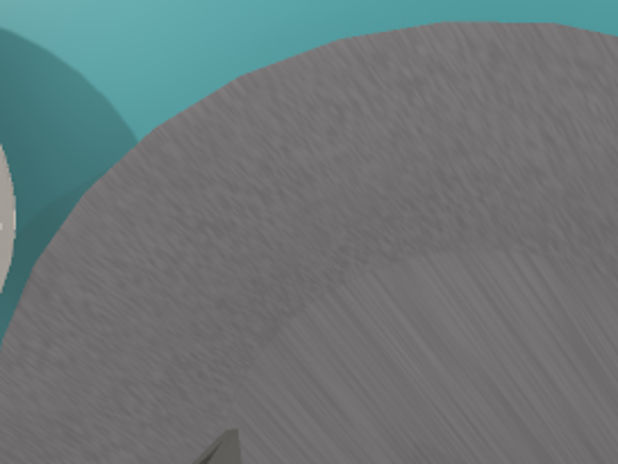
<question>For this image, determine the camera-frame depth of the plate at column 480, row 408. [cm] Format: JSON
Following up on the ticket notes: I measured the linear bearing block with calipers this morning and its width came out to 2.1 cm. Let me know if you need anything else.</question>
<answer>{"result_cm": 17.3}</answer>
